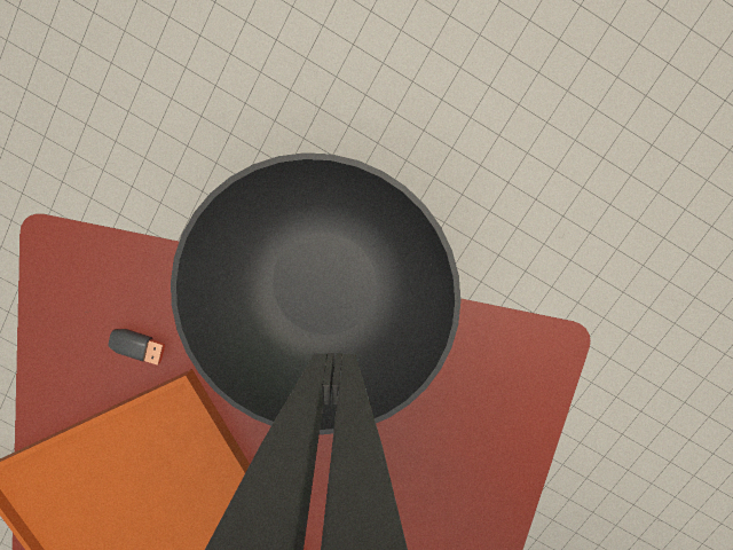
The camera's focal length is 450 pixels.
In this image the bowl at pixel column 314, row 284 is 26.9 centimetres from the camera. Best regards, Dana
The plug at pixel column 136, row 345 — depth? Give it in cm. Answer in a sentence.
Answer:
Relative to the camera, the plug at pixel column 136, row 345 sits at a depth of 27.6 centimetres.
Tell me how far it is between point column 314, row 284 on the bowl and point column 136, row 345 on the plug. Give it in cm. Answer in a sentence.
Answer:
The straight-line distance between point column 314, row 284 on the bowl and point column 136, row 345 on the plug is 11.7 centimetres.
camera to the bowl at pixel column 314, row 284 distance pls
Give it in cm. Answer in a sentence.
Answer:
The distance from the camera to the bowl at pixel column 314, row 284 is 26.9 centimetres.
